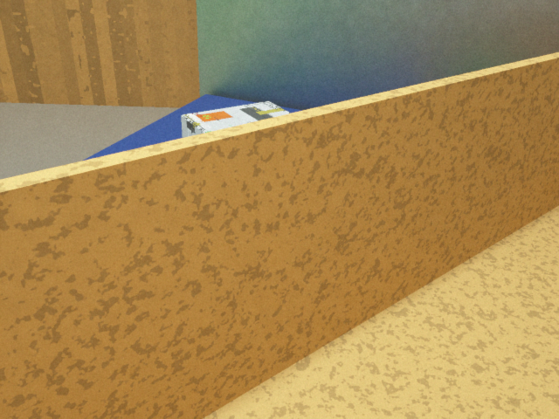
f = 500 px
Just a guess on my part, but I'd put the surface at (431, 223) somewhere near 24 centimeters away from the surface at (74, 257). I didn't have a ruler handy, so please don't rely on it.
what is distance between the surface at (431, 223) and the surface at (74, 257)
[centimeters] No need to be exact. Looks like 18 centimeters.
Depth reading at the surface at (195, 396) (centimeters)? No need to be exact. Roughly 19 centimeters.
